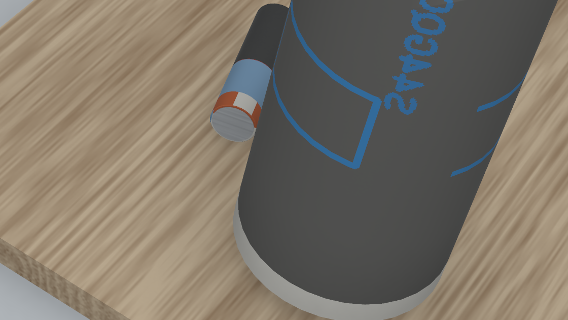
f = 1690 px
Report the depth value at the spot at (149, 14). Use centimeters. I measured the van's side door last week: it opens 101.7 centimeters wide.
~53.3 centimeters
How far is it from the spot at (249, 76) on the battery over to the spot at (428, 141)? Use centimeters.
~10.7 centimeters
